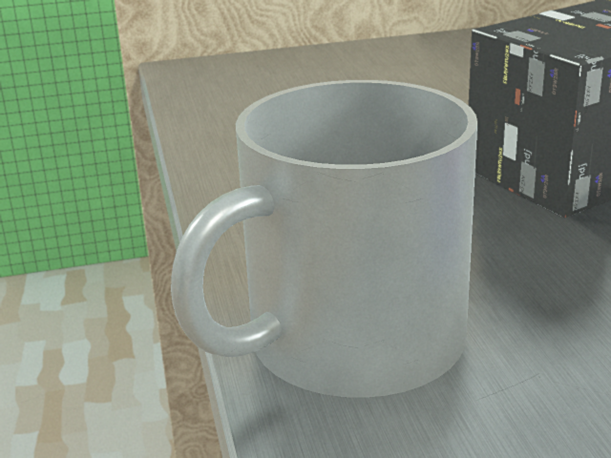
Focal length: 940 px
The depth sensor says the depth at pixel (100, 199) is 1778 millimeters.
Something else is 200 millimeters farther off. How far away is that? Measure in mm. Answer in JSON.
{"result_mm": 1978}
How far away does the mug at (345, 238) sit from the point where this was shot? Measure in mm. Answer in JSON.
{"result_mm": 291}
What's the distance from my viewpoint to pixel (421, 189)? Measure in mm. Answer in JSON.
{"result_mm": 288}
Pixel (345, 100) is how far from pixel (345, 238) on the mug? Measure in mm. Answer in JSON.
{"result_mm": 79}
